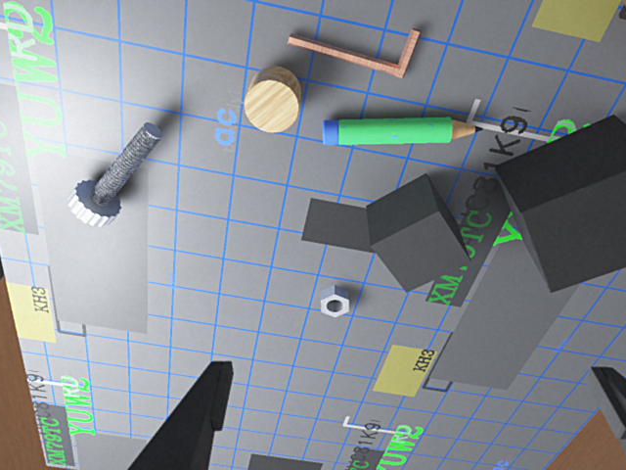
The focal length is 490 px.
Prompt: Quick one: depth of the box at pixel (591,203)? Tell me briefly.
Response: Its depth is about 327 millimetres.

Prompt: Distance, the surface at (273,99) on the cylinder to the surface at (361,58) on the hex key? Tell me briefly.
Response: I get 67 millimetres.

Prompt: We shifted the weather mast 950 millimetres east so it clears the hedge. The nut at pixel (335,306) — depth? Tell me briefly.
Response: Estimated at 473 millimetres.

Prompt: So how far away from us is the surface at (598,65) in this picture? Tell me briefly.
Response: Looks like 341 millimetres.

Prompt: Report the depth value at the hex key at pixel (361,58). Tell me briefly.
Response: It's 337 millimetres away.

